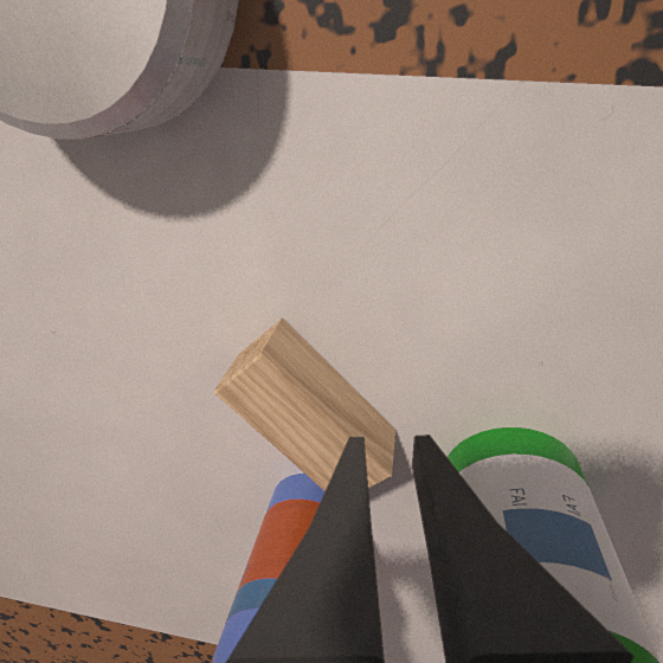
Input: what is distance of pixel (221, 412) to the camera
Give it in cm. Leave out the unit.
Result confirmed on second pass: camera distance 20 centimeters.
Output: 20
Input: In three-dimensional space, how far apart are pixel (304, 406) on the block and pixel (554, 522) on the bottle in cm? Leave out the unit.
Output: 8.5
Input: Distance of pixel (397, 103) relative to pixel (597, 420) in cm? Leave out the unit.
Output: 13.3
